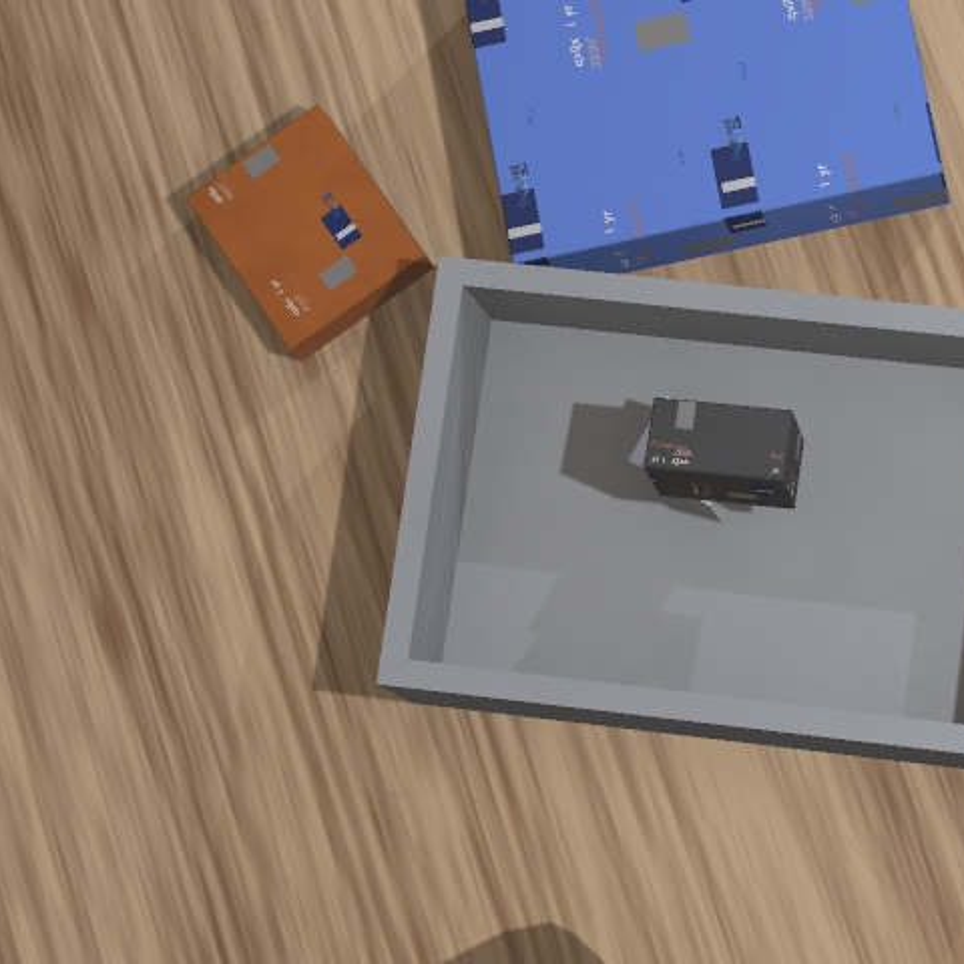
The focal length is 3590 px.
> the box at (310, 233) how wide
0.08 metres
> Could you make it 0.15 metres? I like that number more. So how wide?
0.08 metres
